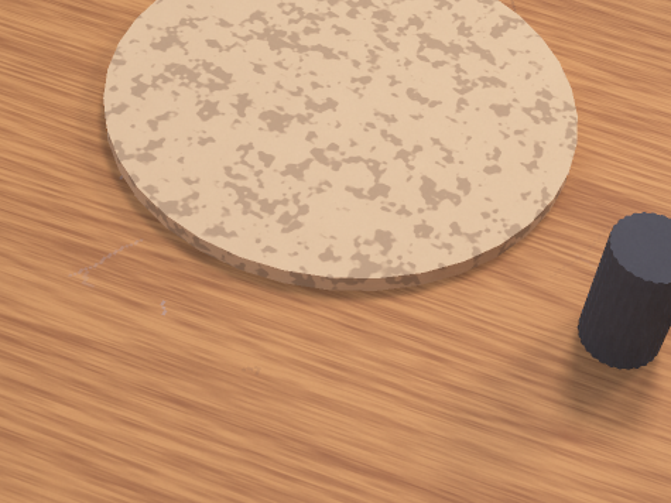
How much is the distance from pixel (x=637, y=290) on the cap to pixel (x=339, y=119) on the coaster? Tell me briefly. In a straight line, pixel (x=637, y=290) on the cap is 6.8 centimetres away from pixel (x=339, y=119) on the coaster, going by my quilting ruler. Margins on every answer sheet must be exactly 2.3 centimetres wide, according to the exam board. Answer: No need to estimate: it's 6.8 centimetres.
